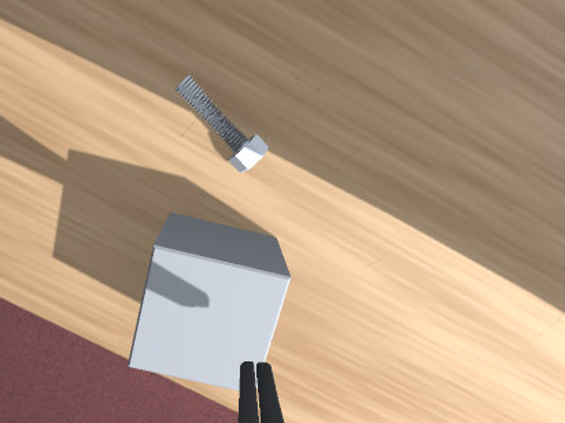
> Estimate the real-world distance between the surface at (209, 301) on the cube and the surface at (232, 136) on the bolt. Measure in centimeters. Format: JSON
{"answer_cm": 6.1}
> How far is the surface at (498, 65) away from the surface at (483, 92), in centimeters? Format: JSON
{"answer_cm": 1}
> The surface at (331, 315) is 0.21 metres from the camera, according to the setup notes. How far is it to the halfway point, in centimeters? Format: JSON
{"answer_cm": 10.5}
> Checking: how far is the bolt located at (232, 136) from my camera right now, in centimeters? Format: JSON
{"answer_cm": 17.5}
